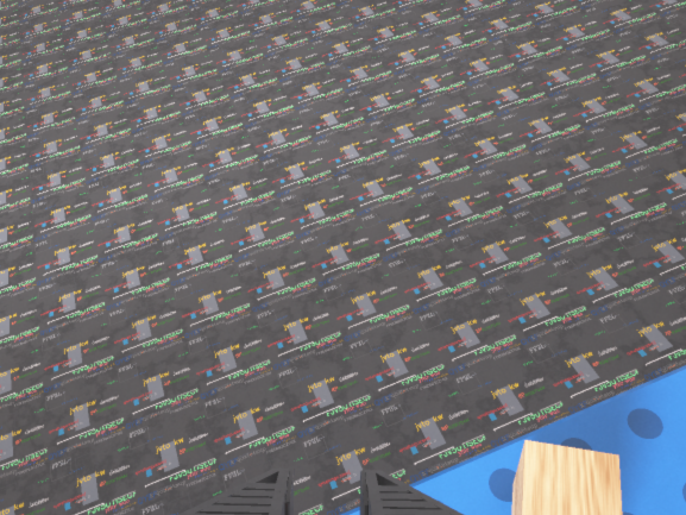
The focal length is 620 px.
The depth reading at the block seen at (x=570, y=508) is 188 millimetres.
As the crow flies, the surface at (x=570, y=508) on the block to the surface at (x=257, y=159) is 1508 millimetres.
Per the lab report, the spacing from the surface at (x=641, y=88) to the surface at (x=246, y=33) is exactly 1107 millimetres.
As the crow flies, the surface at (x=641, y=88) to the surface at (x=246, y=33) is 1107 millimetres.
